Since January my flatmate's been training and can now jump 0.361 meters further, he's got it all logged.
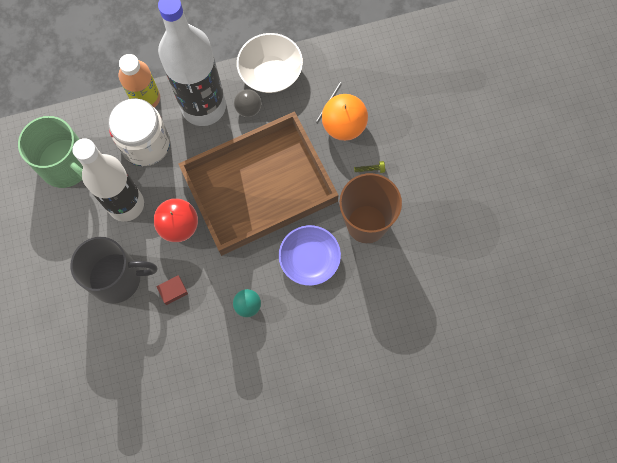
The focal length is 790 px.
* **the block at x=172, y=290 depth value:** 1.211 meters
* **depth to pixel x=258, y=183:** 1.272 meters
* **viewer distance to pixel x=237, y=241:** 1.216 meters
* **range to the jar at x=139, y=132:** 1.202 meters
